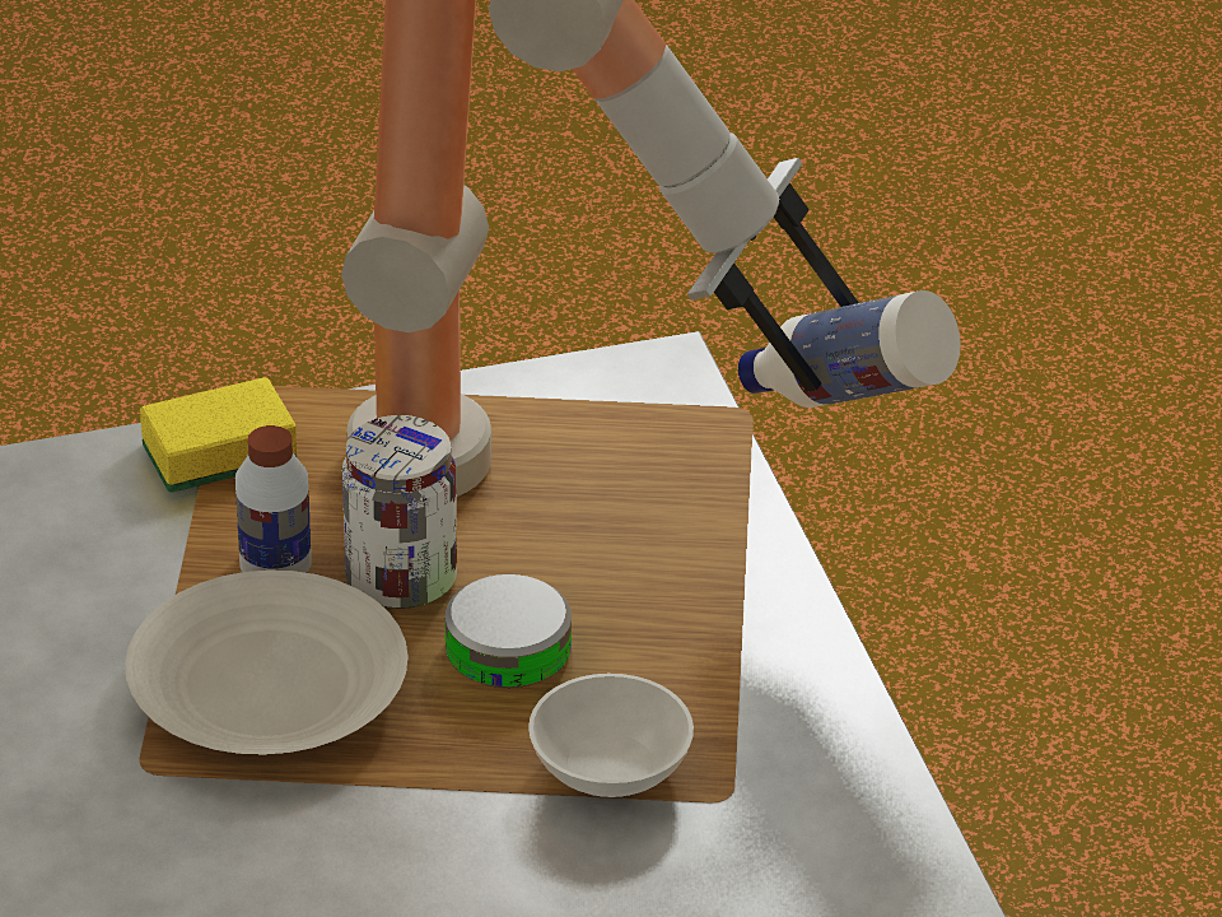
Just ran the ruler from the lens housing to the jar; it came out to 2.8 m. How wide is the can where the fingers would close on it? roughly 0.08 m
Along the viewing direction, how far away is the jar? 2.8 m
